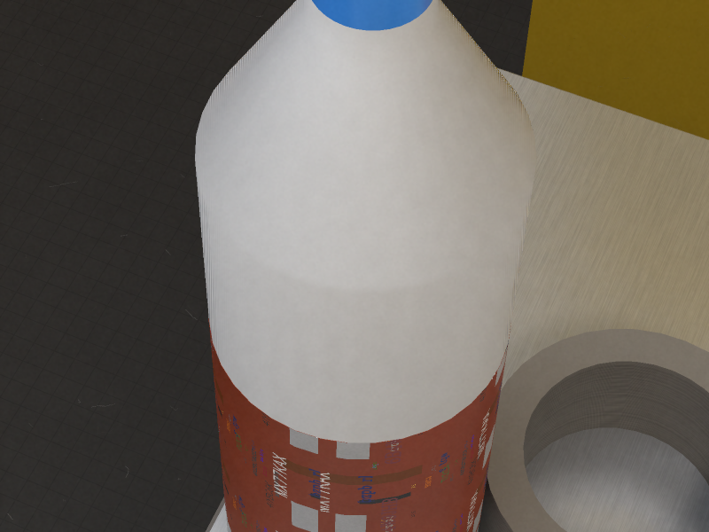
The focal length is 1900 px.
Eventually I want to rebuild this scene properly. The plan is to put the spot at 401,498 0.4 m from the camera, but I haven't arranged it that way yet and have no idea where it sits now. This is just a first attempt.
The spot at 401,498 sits 0.56 m from the camera.
